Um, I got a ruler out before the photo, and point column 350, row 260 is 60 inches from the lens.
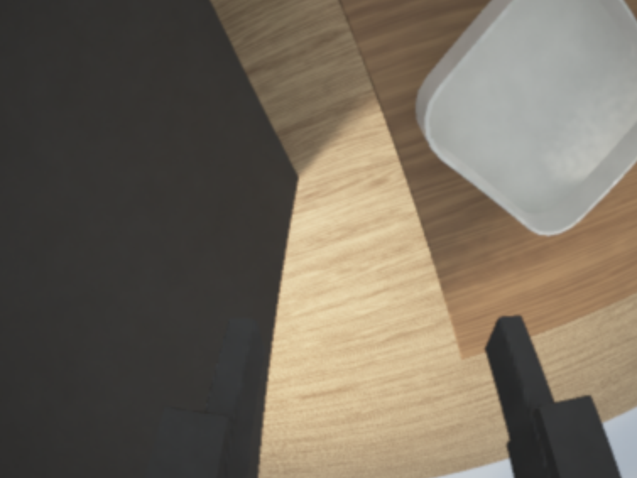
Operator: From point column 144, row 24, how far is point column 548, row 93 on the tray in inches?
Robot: 27.3
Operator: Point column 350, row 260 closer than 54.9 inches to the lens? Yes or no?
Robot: no
